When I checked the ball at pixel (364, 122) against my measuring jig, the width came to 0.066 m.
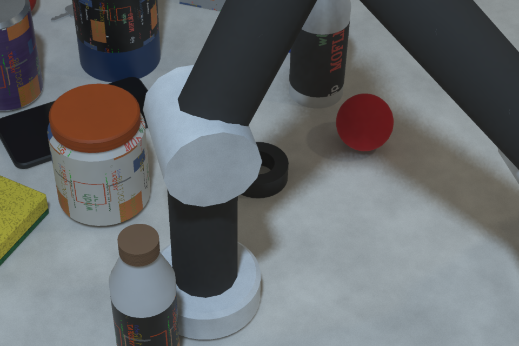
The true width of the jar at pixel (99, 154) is 0.101 m.
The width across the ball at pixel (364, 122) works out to 0.066 m.
